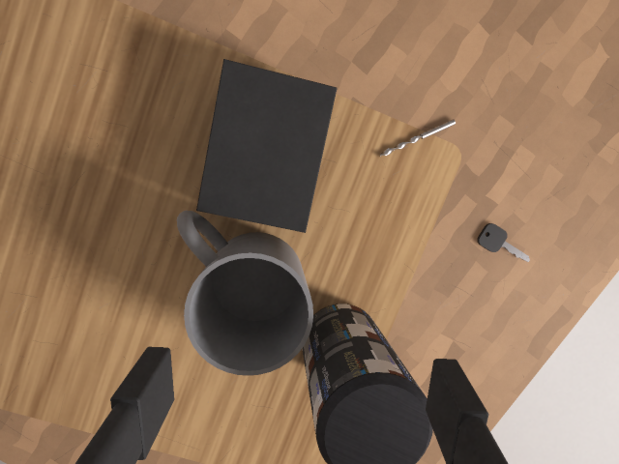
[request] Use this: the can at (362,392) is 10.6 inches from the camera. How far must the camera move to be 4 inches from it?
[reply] 6.6 inches
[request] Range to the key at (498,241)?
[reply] approx. 17.1 inches
